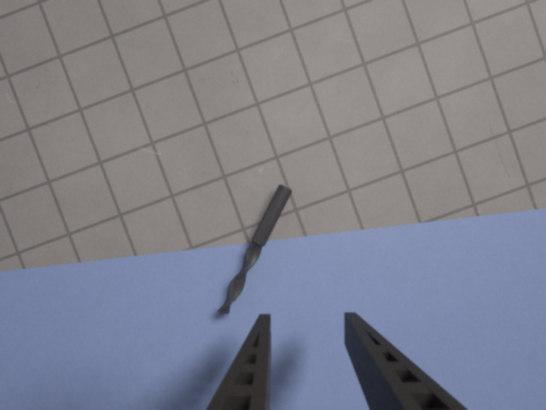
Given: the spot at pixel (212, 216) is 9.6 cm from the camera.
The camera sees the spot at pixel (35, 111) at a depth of 9.5 cm.
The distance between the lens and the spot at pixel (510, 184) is 9.5 cm.
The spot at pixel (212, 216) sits 9.6 cm from the camera.
